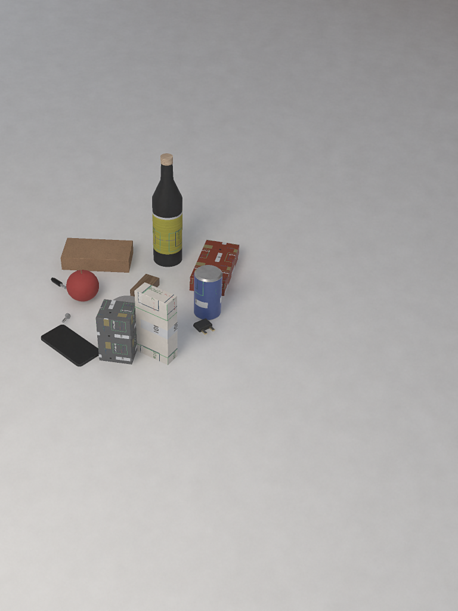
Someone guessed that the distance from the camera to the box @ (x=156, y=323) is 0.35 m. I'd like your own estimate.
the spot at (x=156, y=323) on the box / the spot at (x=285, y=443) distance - 0.38 m.
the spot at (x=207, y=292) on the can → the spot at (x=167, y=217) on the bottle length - 0.25 m.
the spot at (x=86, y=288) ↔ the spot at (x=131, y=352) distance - 0.24 m.
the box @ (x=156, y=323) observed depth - 1.7 m.
